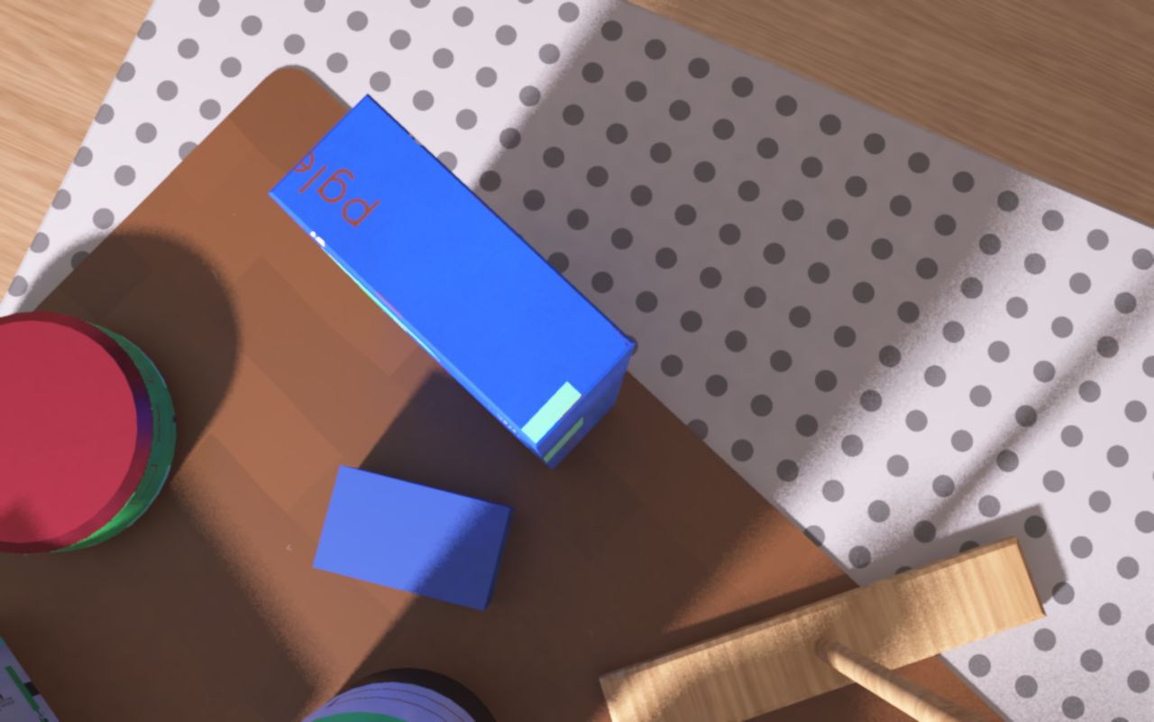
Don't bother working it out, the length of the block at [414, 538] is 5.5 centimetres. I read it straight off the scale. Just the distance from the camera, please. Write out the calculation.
Actual span ≈ 5.5 cm (given)
Edges: (326, 515), (501, 560)
Span in the image = √((501 - 326)² + (560 - 515)²) = 181 px
Focal length ≈ 1270 px
Depth = focal length · actual span / span in the image = 1270 · 5.5 / 181 = 38.6 cm
